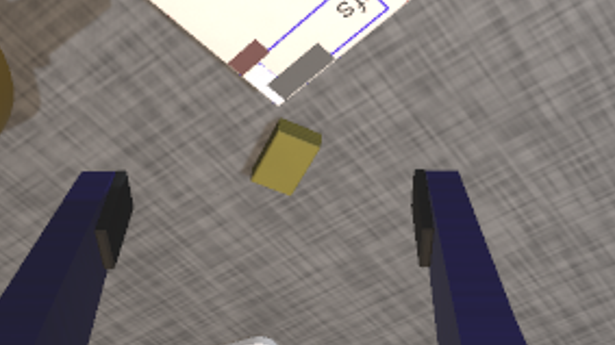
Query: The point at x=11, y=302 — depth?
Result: Depth: 9.8 cm.
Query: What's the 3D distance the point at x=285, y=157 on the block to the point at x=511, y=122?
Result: About 10 cm, straight-line.
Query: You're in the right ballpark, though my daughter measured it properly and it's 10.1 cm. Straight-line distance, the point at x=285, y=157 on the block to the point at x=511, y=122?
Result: No need to estimate: it's 10.1 cm.
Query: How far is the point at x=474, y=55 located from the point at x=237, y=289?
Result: It comes to 18.5 cm.
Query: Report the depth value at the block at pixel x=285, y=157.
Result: 33.6 cm from the camera.
